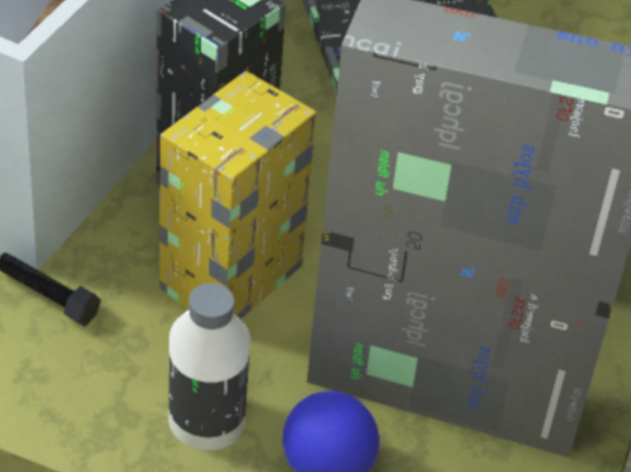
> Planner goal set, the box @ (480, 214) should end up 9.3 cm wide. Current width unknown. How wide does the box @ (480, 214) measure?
roughly 18.9 cm
